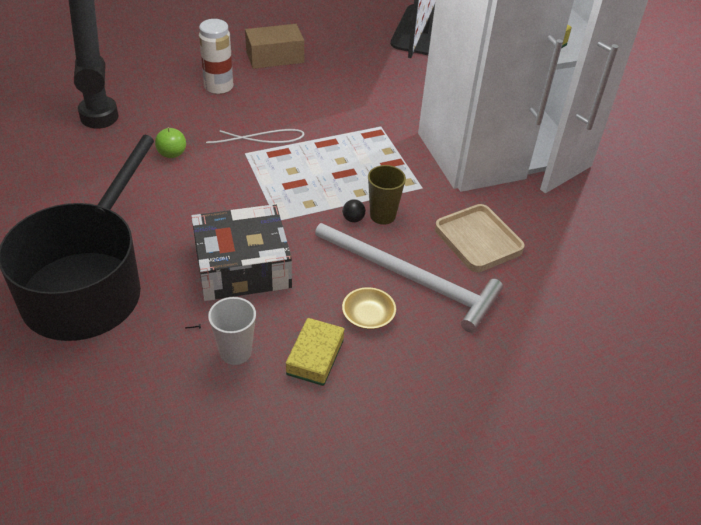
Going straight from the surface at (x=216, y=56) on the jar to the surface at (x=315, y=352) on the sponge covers 757 mm.
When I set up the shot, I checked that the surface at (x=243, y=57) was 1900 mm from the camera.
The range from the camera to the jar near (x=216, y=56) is 1712 mm.
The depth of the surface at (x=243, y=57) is 1900 mm.
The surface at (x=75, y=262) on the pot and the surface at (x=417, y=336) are 616 mm apart.
